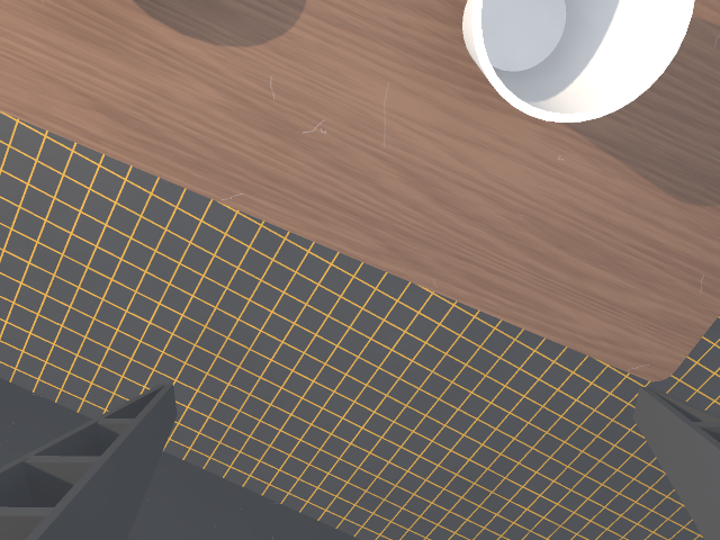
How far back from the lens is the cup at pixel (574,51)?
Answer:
I'd say 232 millimetres.
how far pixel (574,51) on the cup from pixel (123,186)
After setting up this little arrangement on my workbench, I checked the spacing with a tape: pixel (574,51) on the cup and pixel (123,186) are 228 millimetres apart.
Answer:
It's 228 millimetres, as stated.
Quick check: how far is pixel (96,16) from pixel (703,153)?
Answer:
303 millimetres
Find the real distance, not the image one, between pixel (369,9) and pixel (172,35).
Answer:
93 millimetres
